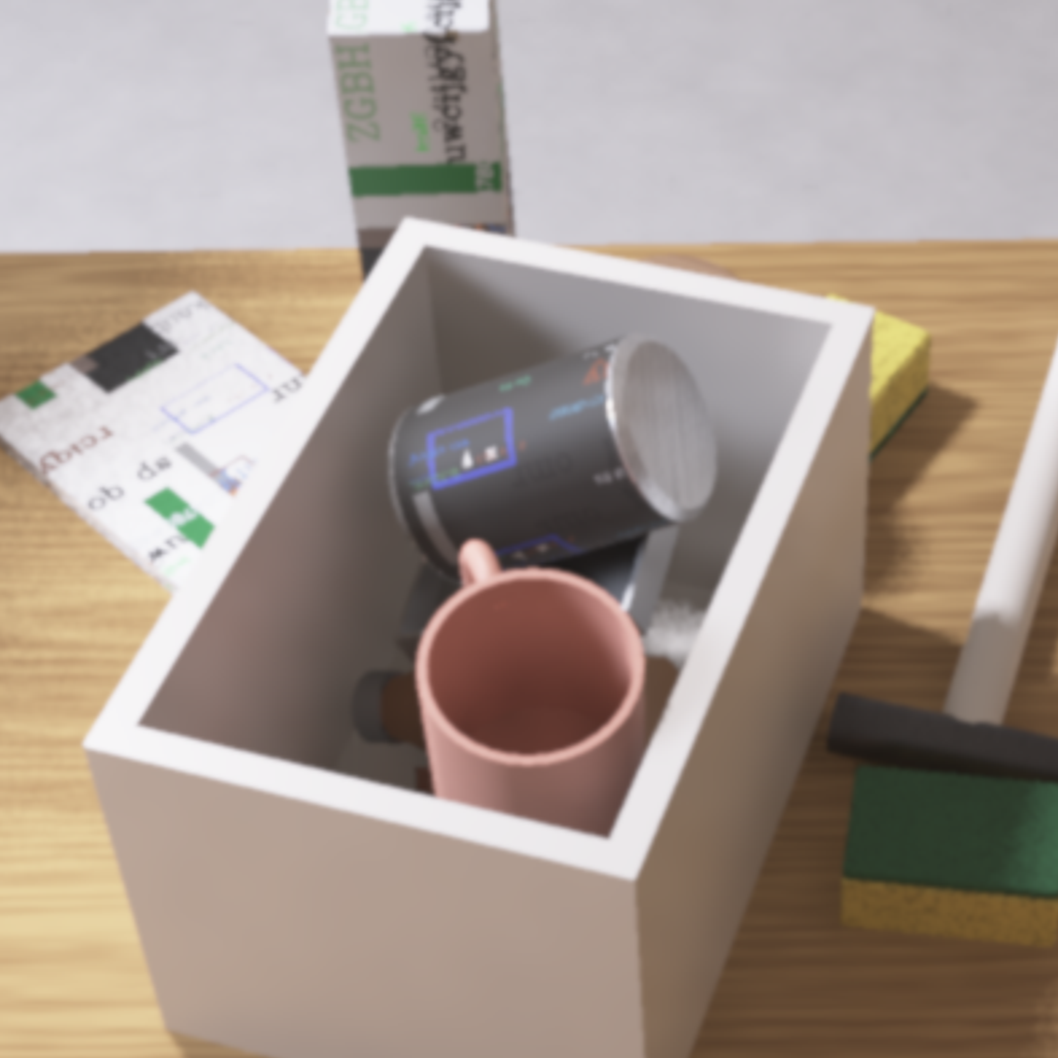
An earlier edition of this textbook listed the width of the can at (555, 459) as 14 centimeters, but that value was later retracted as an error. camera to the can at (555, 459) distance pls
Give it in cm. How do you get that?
True size ≈ 7.0 cm
Edge pixels: (522, 373), (581, 549)
Apparent size = sqrt((581 - 522)^2 + (549 - 373)^2) = 186 px
Focal length ≈ 2690 px
Distance = focal length * true size / apparent size = 2690 * 7.0 / 186 = 101.2 cm
